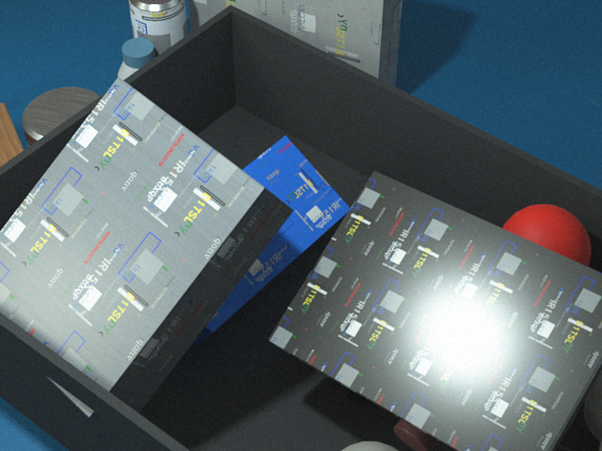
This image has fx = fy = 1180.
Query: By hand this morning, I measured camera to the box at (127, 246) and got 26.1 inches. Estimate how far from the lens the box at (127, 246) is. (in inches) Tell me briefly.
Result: 26.1 inches, going by the figure you gave.
